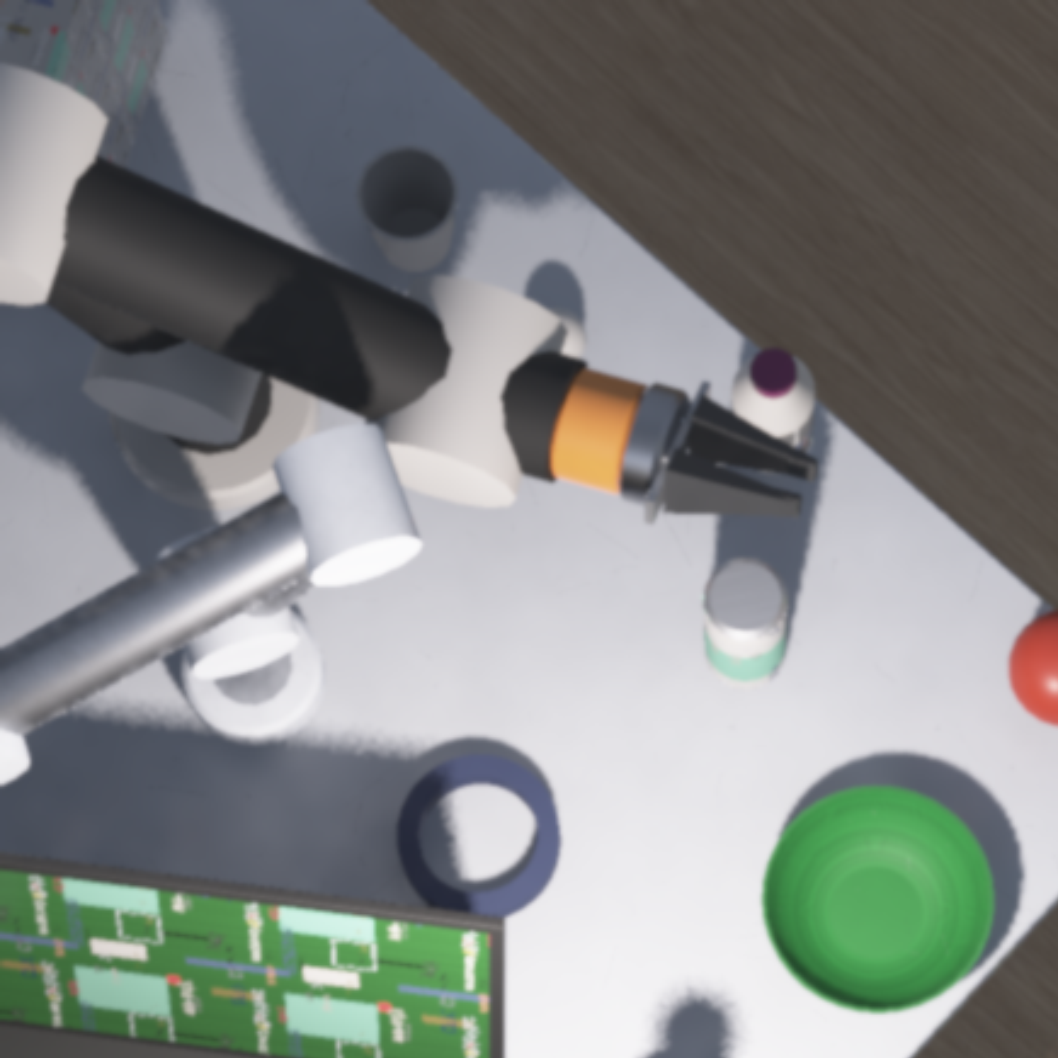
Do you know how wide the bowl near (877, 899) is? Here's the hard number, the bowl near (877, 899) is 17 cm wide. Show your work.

Real size = 17.0 cm (as stated)
There's nothing to calculate: the width is 17.0 cm.
